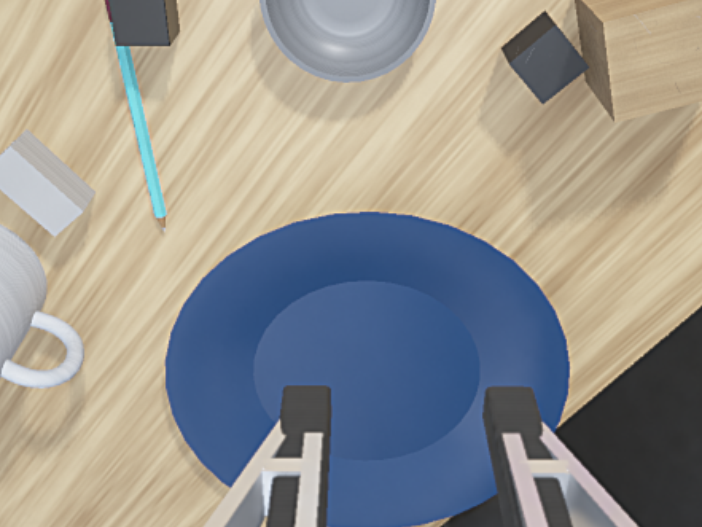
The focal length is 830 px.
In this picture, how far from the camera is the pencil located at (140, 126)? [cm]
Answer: 44.8 cm
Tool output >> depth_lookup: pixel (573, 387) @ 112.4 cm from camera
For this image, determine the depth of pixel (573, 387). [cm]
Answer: 112.4 cm
